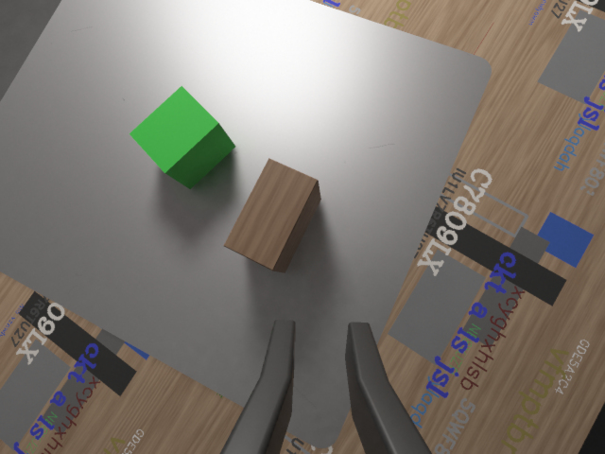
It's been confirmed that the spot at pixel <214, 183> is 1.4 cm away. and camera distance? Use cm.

Roughly 28.9 cm. The 1.4 cm figure must have the wrong number or unit.

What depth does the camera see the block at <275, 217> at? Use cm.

Around 22.2 cm.

